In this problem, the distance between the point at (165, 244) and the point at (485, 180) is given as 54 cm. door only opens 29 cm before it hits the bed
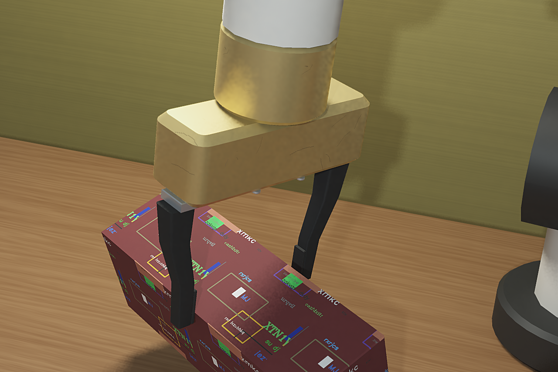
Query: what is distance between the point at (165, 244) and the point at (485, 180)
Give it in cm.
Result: 54 cm
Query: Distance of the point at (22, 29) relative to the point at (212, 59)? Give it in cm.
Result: 21.3 cm
